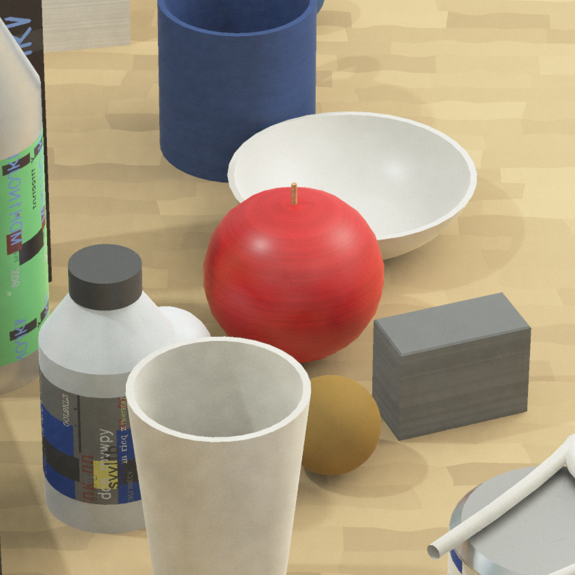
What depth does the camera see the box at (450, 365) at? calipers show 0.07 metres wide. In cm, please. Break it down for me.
Actual size = 7.0 cm (from the question)
Edges: (372, 383), (529, 349)
Size in pixels = sqrt((529 - 372)**2 + (383 - 349)**2) = 161 px
Focal length ~ 3610 px
Distance = focal length * actual size / size in pixels = 3610 * 7.0 / 161 = 157.0 cm
